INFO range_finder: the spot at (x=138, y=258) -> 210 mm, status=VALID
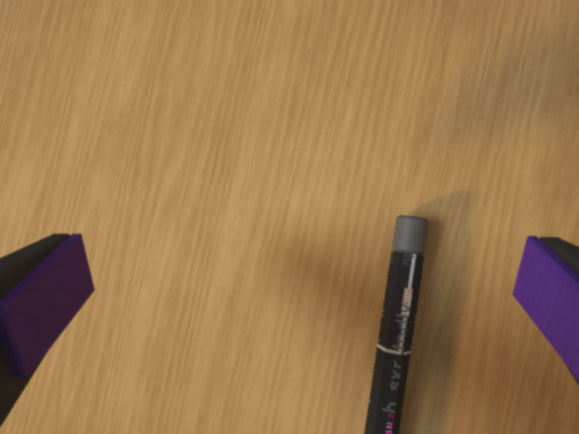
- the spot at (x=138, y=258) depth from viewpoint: 210 mm
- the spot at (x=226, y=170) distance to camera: 204 mm
